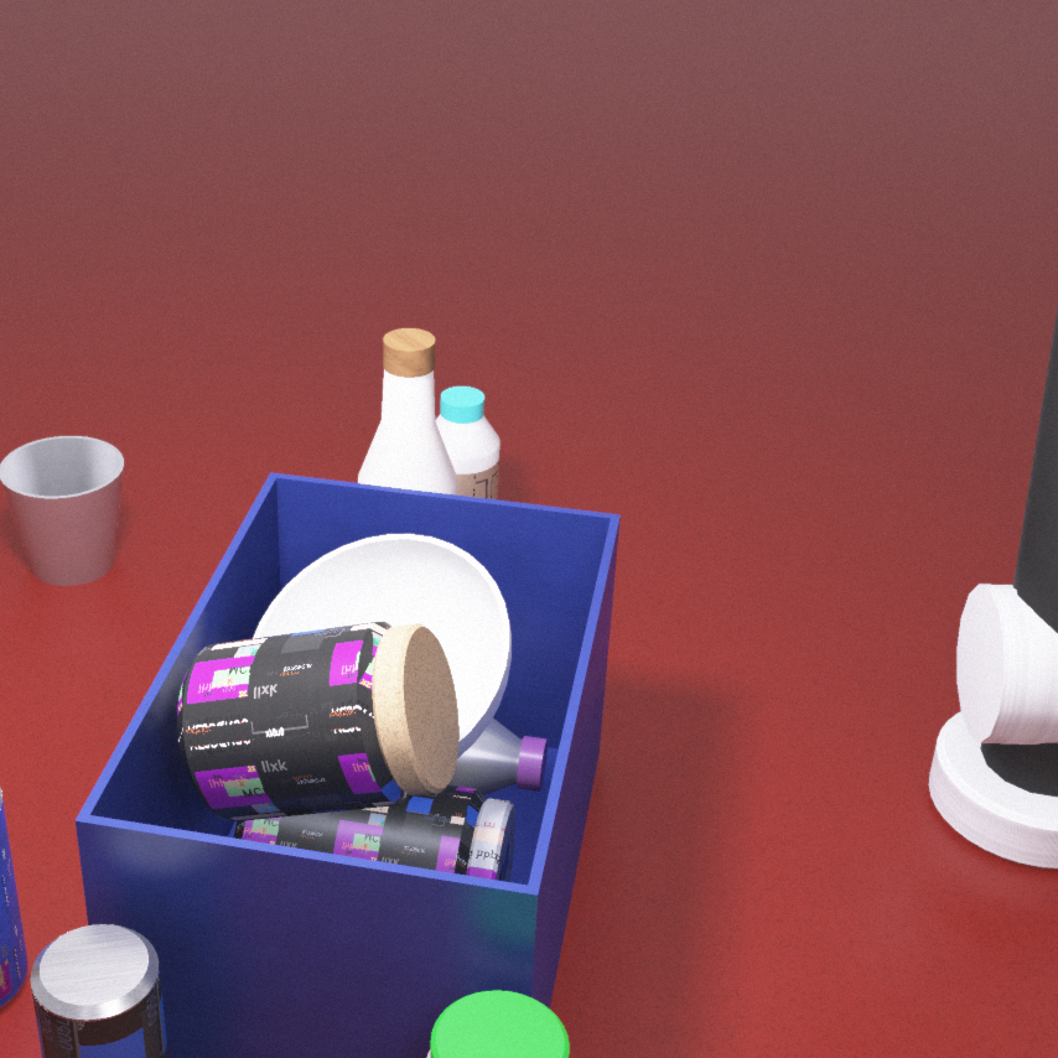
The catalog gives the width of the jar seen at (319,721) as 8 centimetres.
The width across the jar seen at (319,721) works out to 8 centimetres.
